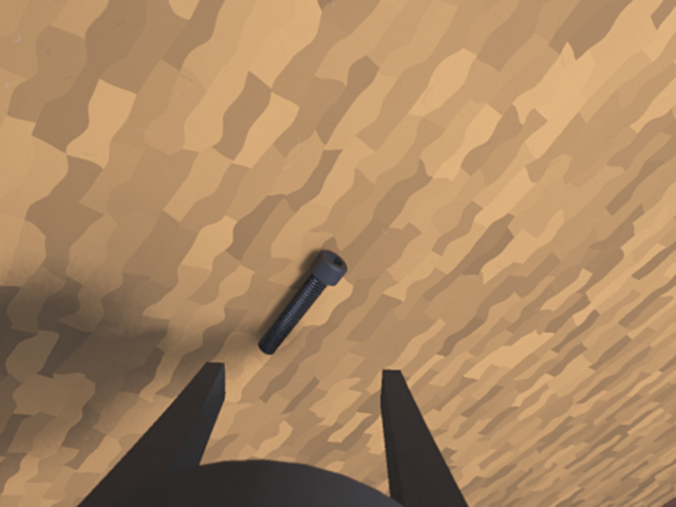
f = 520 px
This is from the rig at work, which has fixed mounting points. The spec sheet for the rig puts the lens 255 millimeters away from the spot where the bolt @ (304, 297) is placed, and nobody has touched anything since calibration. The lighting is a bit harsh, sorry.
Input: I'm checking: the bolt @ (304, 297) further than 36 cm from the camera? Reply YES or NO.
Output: NO
